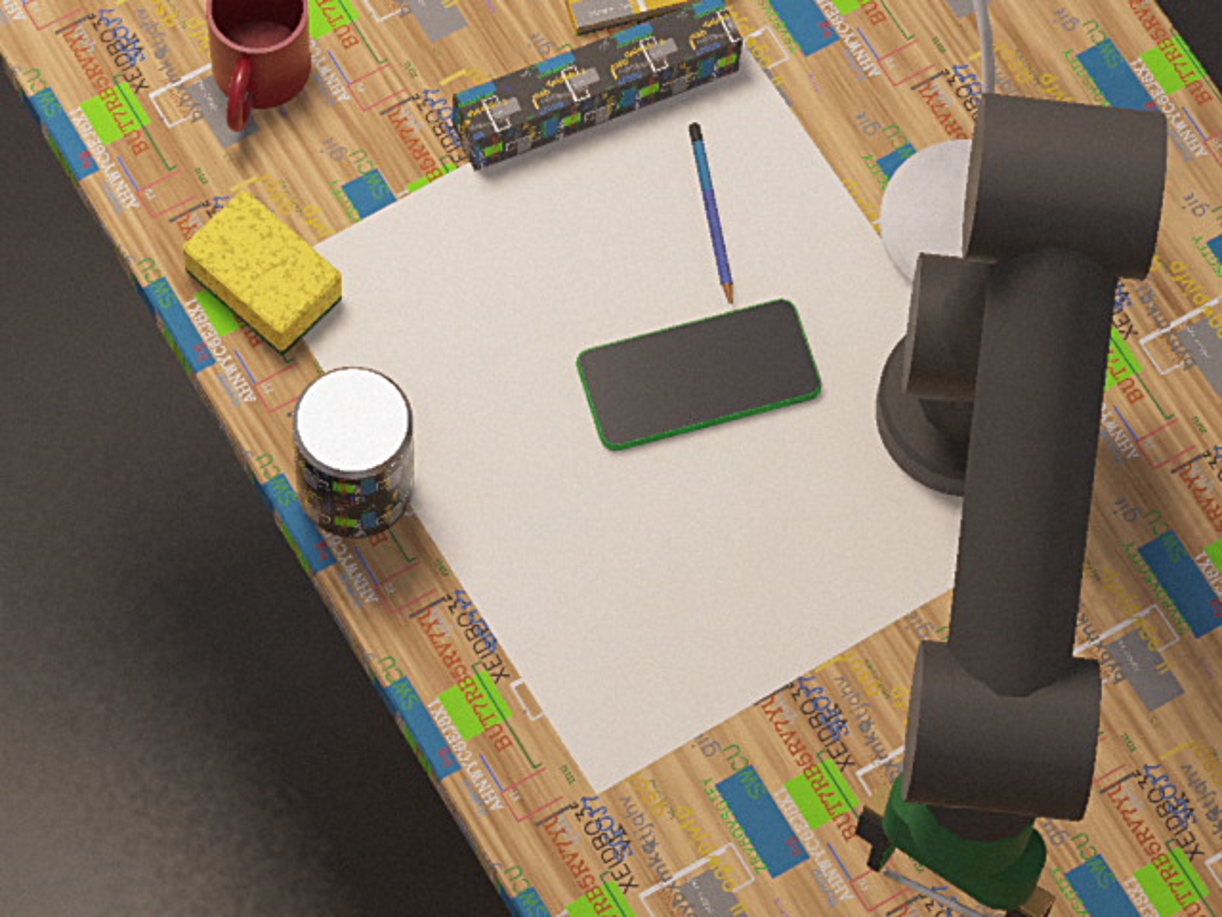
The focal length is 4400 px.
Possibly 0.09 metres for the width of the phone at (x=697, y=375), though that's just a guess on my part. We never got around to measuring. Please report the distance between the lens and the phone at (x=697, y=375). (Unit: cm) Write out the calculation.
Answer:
Actual span ≈ 7.0 cm
Endpoints: (685, 324), (711, 424)
Apparent span = √((711 - 685)² + (424 - 324)²) = 103 px
Distance from the camera = focal length × actual span / apparent span = 4400 × 7.0 / 103 = 299.0 cm
